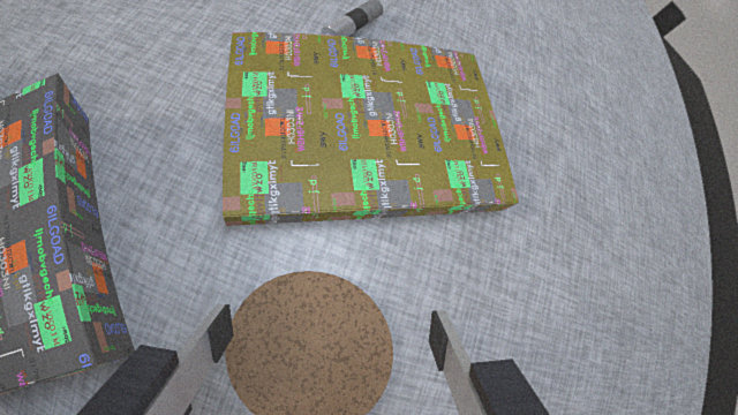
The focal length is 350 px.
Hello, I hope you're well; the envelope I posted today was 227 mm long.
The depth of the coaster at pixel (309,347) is 197 mm.
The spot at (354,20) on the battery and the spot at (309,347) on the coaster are 251 mm apart.
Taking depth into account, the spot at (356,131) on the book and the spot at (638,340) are 353 mm apart.
